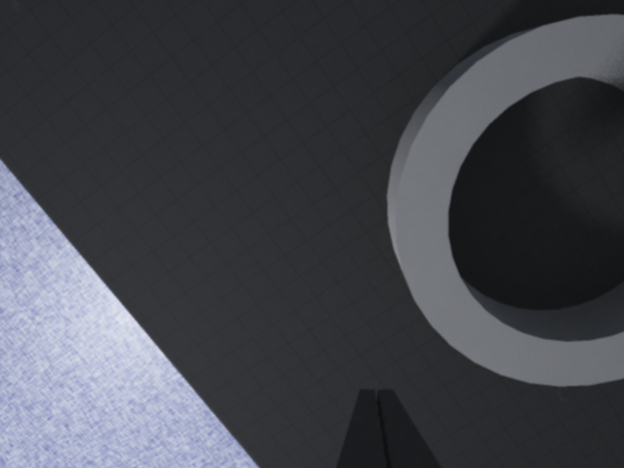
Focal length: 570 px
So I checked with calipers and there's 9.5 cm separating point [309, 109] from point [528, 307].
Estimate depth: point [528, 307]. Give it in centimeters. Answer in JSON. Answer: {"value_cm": 18.6}
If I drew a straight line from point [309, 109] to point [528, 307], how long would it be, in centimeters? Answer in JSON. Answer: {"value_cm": 9.5}
